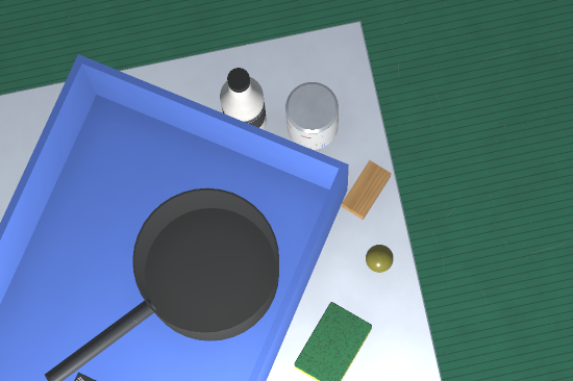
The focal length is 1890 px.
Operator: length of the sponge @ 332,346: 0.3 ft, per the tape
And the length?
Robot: 0.3 ft
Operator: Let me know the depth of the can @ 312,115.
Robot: about 7.4 ft
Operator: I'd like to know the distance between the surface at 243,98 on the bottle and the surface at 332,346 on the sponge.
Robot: about 1.1 ft
